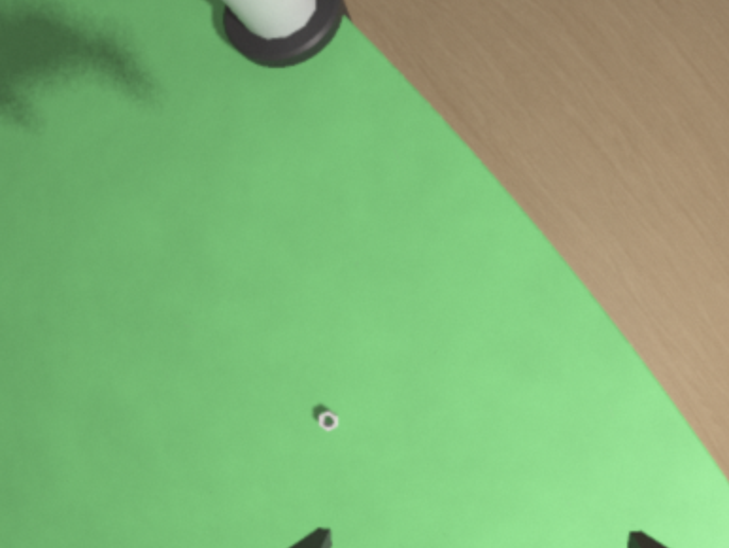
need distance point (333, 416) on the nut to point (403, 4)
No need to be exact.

1.13 m

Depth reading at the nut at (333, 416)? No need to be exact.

0.39 m

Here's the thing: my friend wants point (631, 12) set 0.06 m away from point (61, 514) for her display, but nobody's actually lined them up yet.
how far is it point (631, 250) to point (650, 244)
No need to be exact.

0.05 m

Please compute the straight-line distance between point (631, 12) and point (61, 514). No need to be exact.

1.46 m

